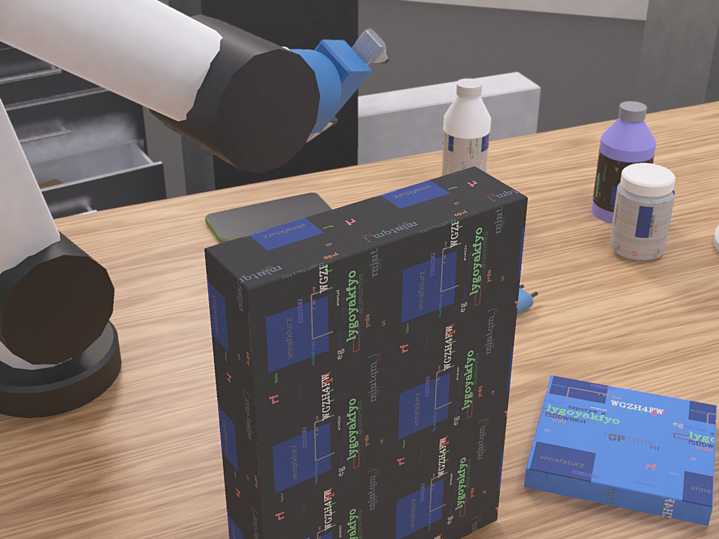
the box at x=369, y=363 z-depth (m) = 0.673
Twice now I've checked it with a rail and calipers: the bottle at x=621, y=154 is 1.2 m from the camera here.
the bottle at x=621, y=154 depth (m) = 1.2
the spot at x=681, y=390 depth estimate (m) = 0.975
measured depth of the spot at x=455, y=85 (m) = 2.796
